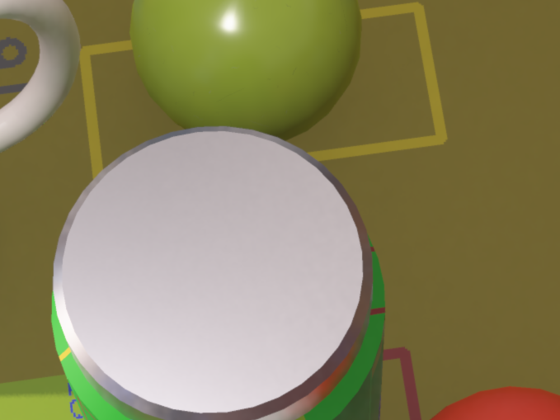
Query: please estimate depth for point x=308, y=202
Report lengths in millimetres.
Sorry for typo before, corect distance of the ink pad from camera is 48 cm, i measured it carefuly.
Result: 405
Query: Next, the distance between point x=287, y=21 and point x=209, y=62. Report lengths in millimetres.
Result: 22
